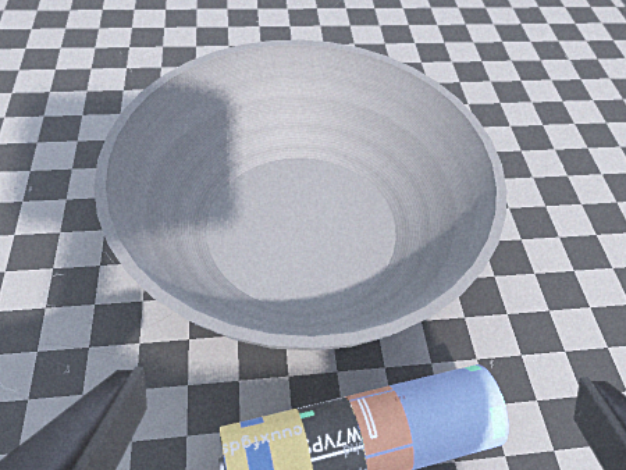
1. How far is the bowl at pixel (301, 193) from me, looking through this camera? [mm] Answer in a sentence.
The depth of the bowl at pixel (301, 193) is 213 mm.
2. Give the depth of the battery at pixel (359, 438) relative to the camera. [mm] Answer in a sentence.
The distance between the lens and the battery at pixel (359, 438) is 147 mm.
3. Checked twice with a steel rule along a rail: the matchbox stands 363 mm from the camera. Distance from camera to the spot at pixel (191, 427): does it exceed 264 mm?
no
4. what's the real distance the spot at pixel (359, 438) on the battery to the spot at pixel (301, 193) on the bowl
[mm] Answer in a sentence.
As the crow flies, the spot at pixel (359, 438) on the battery to the spot at pixel (301, 193) on the bowl is 92 mm.
